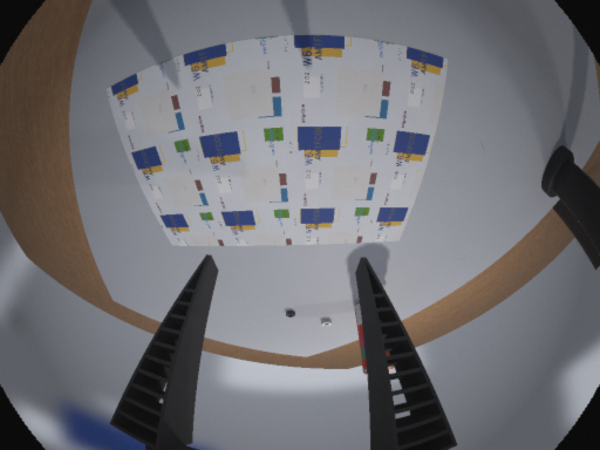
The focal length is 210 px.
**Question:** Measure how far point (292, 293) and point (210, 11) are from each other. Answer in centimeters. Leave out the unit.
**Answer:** 36.2

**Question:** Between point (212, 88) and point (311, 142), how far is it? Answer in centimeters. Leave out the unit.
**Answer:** 9

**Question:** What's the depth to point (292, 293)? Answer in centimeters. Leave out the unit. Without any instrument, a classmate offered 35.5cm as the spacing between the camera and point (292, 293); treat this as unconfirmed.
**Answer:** 33

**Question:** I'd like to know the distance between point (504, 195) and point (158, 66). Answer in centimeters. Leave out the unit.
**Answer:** 40.9

